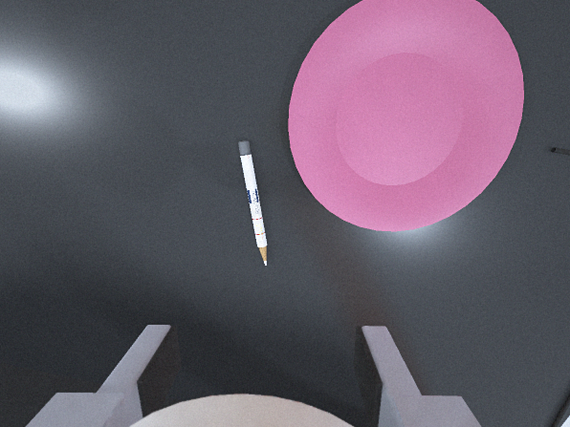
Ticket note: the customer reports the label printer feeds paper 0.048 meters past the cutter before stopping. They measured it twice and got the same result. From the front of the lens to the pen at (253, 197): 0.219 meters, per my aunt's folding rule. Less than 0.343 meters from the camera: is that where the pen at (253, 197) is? Yes
